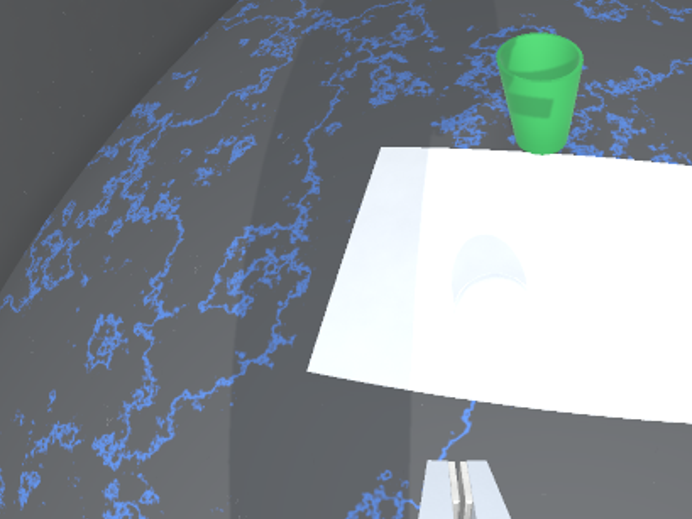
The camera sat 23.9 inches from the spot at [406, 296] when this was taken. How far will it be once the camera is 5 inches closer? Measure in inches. 18.9 inches
